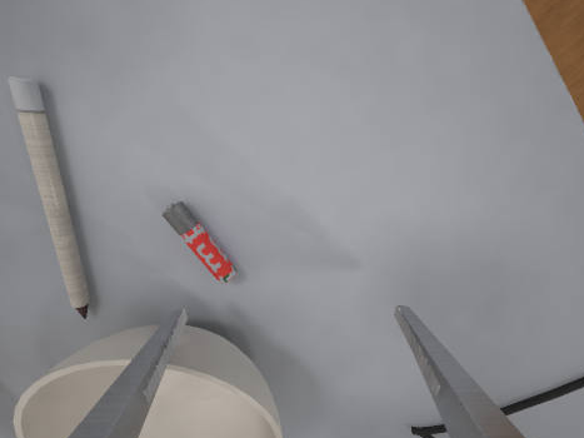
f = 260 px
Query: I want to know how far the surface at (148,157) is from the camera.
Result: It's about 4.5 inches away.
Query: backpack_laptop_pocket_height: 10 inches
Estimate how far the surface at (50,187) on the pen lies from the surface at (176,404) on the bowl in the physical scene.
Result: ~6.1 inches
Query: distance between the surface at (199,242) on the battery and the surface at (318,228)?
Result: About 2.2 inches, straight-line.
